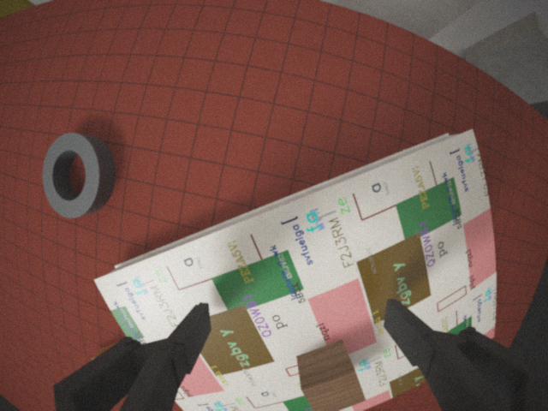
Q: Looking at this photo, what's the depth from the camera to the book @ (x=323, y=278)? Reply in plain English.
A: It's 13.3 centimeters away.
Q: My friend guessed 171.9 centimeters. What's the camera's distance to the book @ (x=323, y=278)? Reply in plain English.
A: Depth: 13.3 centimeters.
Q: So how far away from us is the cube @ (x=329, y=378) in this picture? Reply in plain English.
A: I'd estimate 11.1 centimeters.
